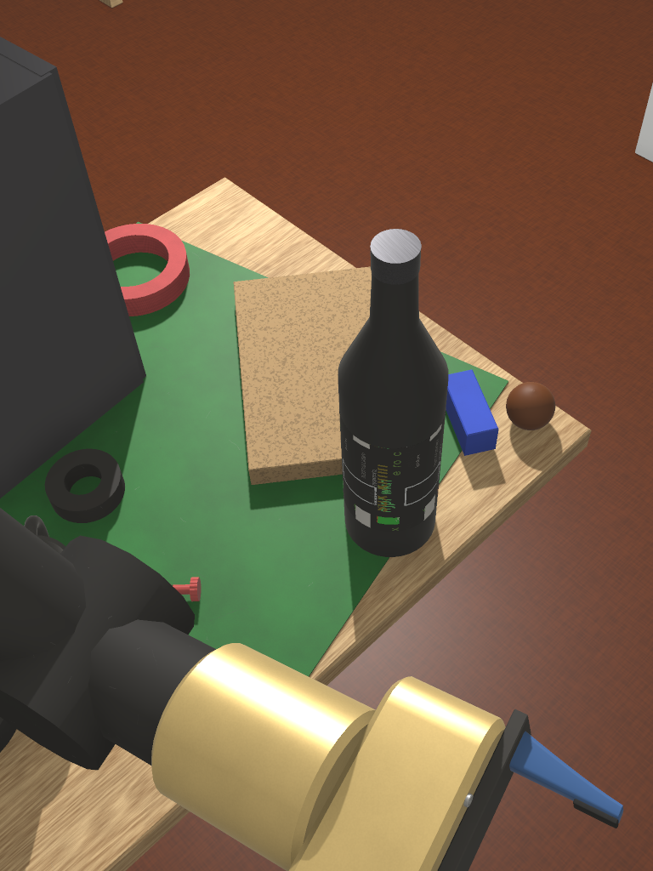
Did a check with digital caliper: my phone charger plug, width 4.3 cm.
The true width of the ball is 4.1 cm.
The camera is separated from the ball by 83.2 cm.
